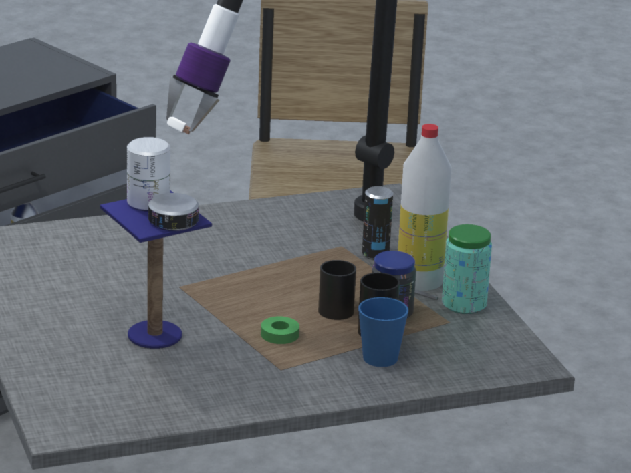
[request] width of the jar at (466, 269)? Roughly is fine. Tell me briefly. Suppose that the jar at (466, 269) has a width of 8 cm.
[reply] 8 cm wide.
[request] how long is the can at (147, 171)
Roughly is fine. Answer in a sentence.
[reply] It's 11 cm long.
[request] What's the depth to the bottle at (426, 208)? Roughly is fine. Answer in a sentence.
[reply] That's 374 cm.
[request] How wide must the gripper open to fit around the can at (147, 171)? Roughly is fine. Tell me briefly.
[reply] 7 cm
